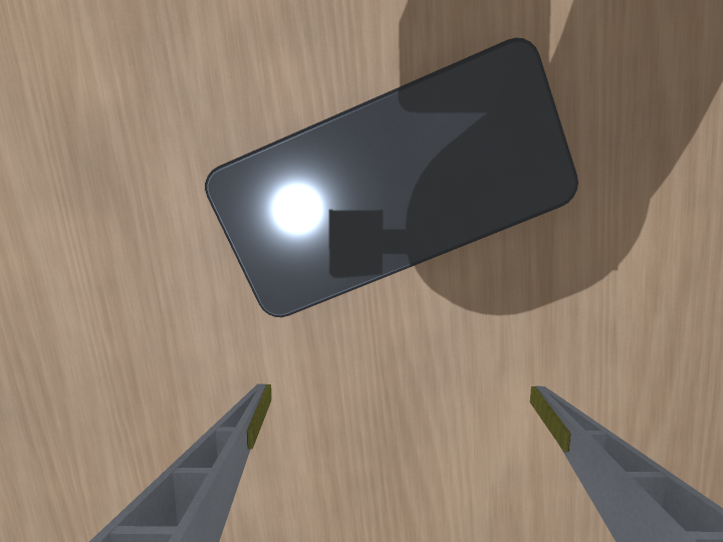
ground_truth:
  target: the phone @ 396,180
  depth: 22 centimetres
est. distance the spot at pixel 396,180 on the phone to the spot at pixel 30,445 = 23 centimetres.
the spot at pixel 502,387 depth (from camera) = 25 centimetres.
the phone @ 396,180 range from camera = 22 centimetres.
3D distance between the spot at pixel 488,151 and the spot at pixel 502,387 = 12 centimetres.
